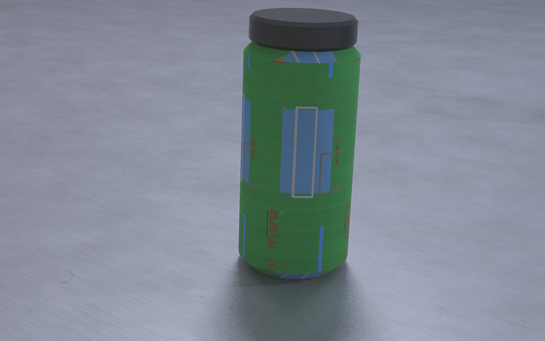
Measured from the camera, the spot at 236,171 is 679 mm away.
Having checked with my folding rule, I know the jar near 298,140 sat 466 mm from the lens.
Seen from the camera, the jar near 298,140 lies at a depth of 466 mm.
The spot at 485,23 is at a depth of 1488 mm.
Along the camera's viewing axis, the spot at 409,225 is 583 mm out.
